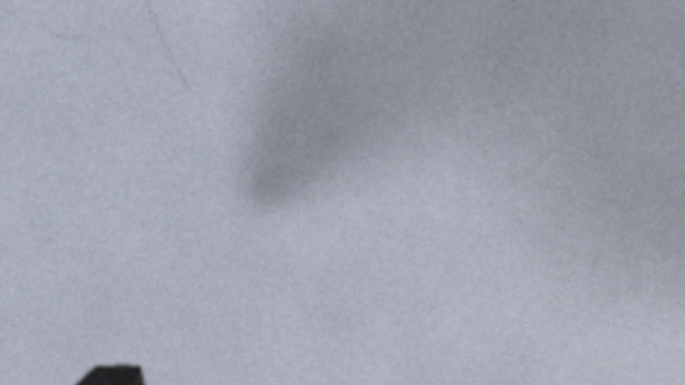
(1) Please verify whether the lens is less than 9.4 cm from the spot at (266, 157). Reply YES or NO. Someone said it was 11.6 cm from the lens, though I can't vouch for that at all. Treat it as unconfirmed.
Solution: NO.
